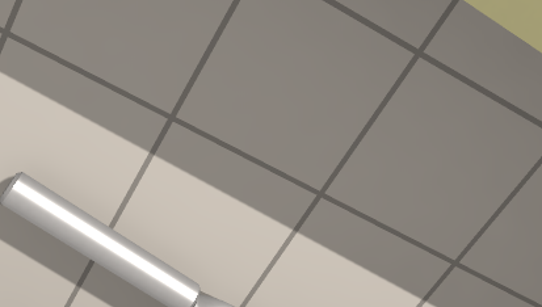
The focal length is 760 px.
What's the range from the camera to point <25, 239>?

It's about 9.6 cm away.

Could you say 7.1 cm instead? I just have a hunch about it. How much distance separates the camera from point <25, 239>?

Somewhere near 9.6 cm.

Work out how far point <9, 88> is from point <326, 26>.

~3.7 cm

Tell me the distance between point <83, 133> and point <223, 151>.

About 1.7 cm.

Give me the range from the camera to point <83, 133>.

About 9 cm from the camera.

